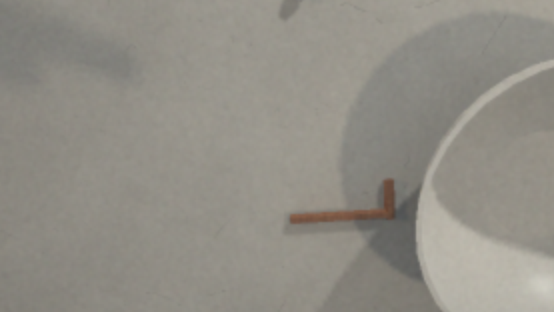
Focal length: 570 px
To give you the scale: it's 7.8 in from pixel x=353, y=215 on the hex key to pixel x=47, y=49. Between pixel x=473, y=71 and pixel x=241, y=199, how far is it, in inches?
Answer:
6.1 in
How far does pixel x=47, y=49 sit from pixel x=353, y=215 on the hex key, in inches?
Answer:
7.8 in
